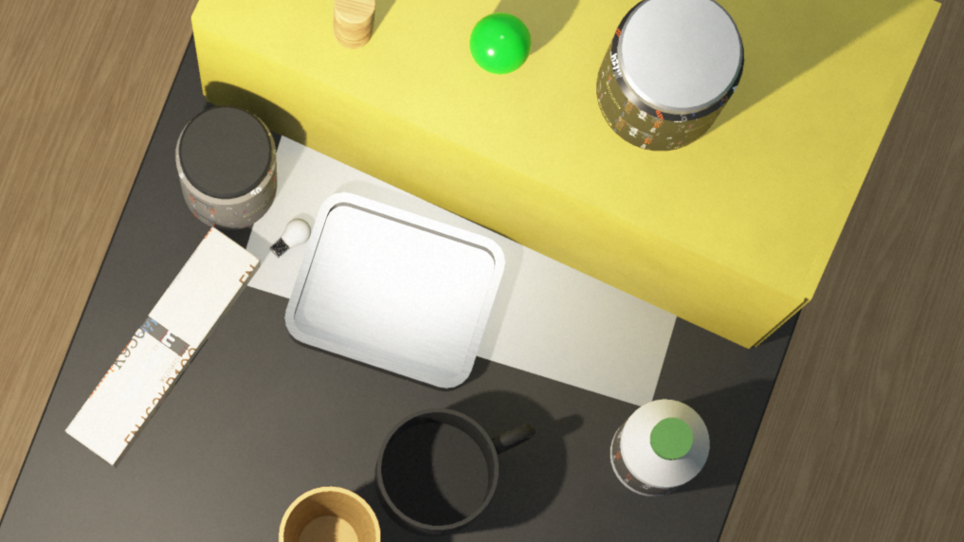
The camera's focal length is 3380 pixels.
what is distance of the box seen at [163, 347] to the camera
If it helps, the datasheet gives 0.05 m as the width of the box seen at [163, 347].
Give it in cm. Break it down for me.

Physical size ≈ 5.0 cm (from the question)
Edge pixels: (139, 329), (189, 365)
Size in pixels = √((189 - 139)² + (365 - 329)²) = 62 px
Depth = focal length · physical size / size in pixels = 3380 · 5.0 / 62 = 272.6 cm
